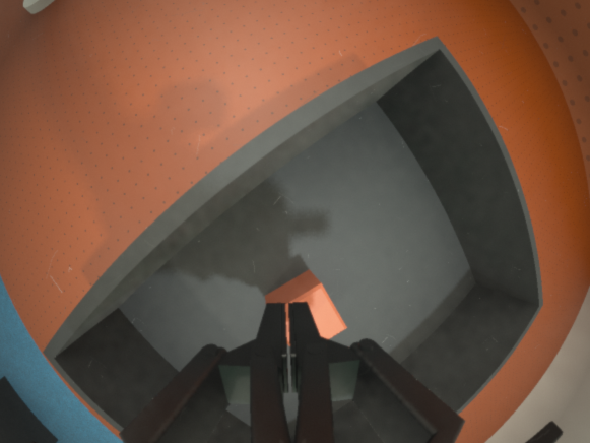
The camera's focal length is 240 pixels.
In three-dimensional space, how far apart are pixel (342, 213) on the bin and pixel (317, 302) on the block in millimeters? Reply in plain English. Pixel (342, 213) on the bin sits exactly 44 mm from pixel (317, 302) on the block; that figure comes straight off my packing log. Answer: Measured in 3D, the distance from pixel (342, 213) on the bin to pixel (317, 302) on the block is 44 mm.
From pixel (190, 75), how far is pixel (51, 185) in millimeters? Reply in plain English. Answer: Measured in 3D, the distance from pixel (190, 75) to pixel (51, 185) is 103 mm.
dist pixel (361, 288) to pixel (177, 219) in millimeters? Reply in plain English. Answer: Measured point to point, pixel (361, 288) and pixel (177, 219) are 94 mm apart.
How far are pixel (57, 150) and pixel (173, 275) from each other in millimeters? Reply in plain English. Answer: Straight-line distance, pixel (57, 150) to pixel (173, 275): 106 mm.
